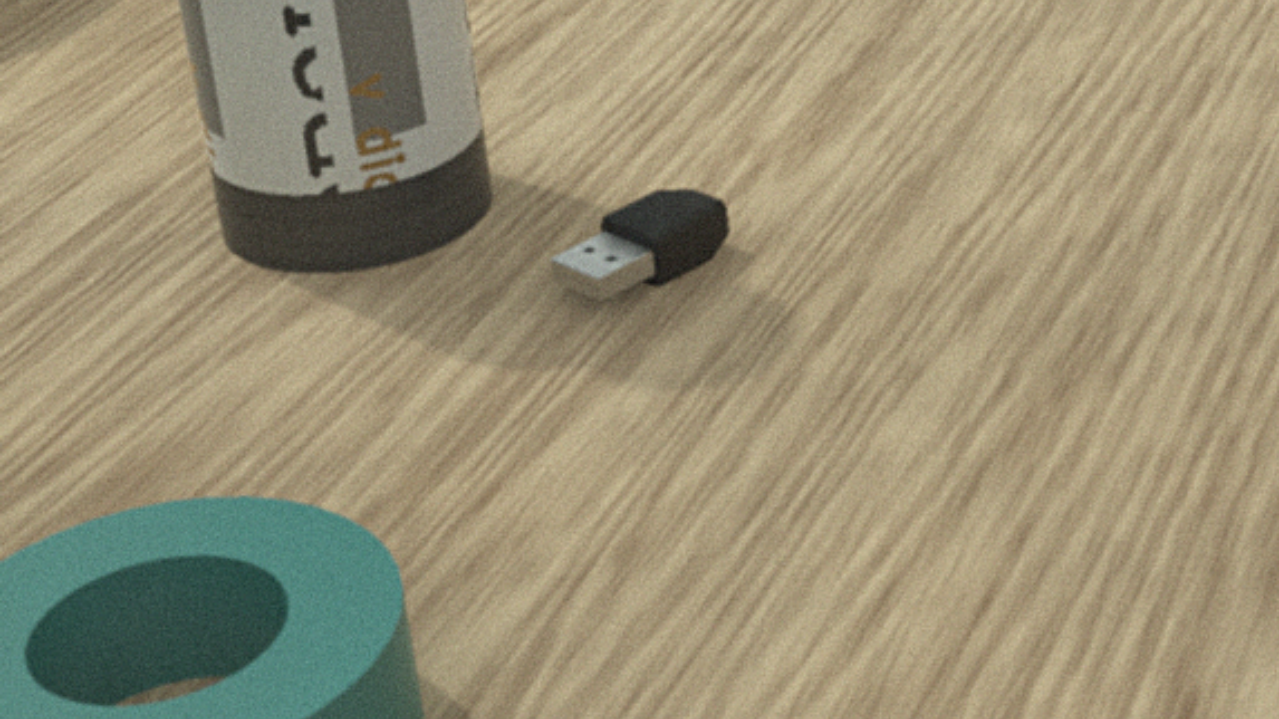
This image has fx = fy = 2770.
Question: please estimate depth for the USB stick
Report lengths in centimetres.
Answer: 45.3 centimeters.

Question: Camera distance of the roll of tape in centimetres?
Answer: 36 centimeters.

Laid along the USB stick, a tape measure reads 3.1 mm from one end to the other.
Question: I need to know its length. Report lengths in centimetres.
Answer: Roughly 3.1 centimeters. The 3.1 mm figure must have the wrong number or unit.

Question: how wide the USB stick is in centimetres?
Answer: 1.4 centimeters.

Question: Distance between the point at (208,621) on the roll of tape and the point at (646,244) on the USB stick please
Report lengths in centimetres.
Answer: 11.4 centimeters.

